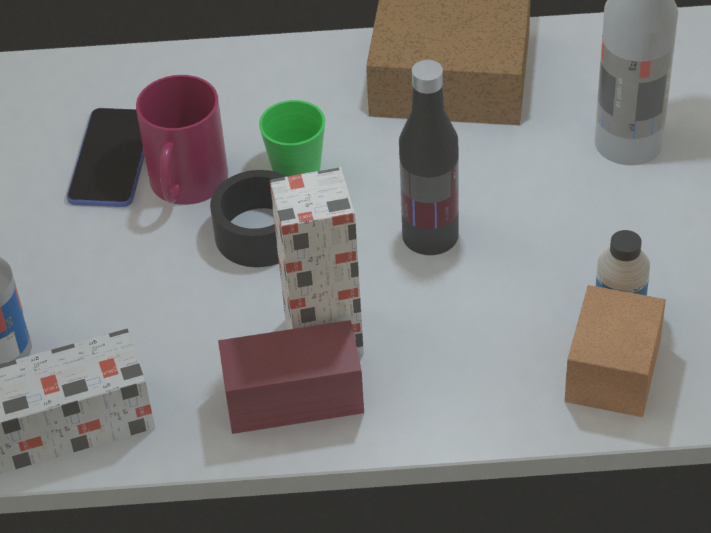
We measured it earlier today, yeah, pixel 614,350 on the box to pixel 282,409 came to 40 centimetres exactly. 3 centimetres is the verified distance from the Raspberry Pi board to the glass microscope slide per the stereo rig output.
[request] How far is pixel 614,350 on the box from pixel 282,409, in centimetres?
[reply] 40 centimetres
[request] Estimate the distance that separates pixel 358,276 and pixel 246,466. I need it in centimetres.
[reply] around 26 centimetres
